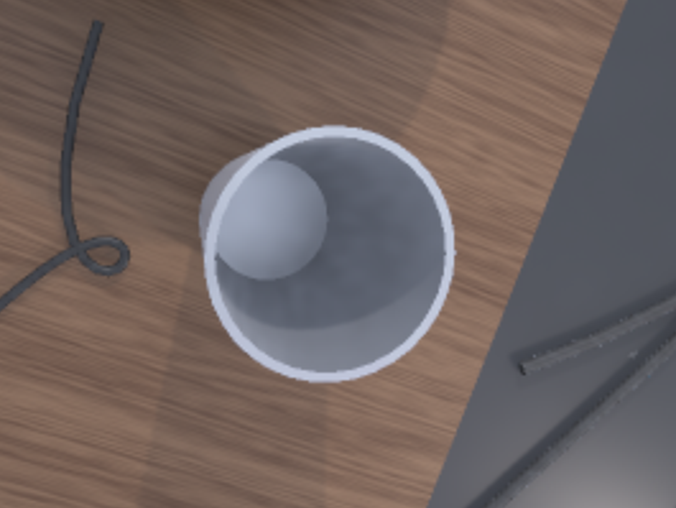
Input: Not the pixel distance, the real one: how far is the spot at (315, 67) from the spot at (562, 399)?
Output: around 0.186 metres
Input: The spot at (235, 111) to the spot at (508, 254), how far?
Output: around 0.133 metres
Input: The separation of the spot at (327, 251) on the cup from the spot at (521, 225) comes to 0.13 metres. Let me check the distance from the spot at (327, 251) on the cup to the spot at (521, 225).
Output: 0.13 metres
